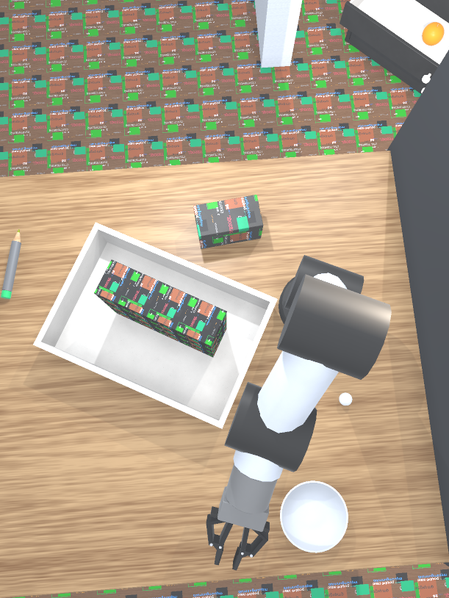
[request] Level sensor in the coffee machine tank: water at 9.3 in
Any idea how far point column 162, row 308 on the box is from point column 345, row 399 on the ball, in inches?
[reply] 15.5
